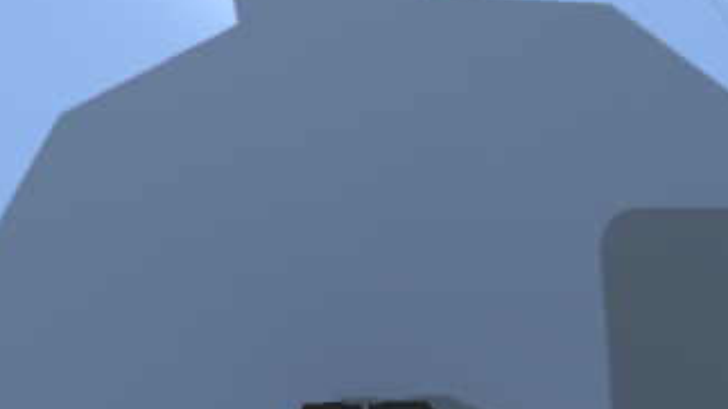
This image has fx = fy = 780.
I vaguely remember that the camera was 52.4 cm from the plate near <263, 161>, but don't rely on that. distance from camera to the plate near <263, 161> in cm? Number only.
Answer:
8
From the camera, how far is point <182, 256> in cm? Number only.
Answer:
8.4
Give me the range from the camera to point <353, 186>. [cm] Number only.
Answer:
8.2
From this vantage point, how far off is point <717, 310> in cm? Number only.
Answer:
9.2
